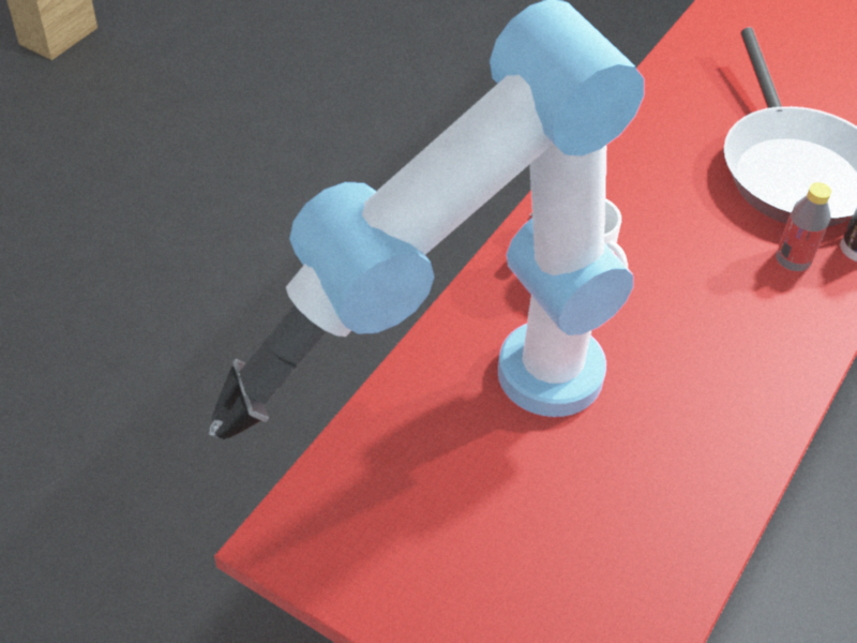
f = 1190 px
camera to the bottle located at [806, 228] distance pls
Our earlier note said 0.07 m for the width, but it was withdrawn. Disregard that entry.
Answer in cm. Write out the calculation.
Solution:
Physical size ≈ 4.9 cm
Opposite edges: (789, 219), (824, 233)
Size in pixels = √((824 − 789)² + (233 − 219)²) = 38 px
Depth = focal length × physical size / size in pixels = 1190 × 4.9 / 38 = 153.4 cm
